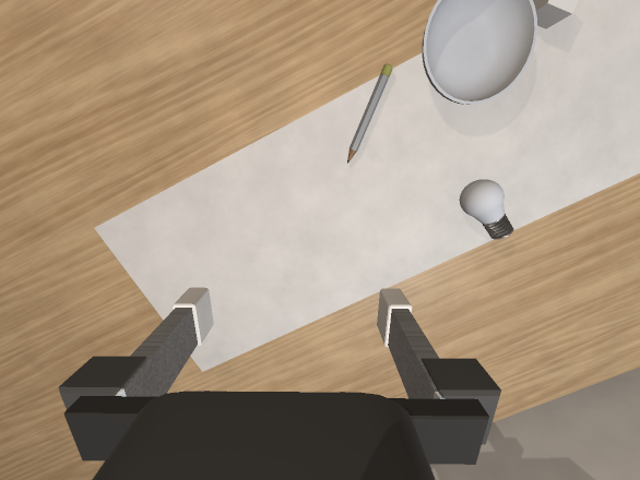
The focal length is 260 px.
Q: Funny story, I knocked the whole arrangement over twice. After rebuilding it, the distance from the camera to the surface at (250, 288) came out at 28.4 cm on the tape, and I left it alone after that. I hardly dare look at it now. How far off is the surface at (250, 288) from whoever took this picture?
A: 28.4 cm
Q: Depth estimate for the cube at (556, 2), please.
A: 21.6 cm
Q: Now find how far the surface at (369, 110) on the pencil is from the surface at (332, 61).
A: 5.4 cm
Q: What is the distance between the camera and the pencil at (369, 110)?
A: 24 cm
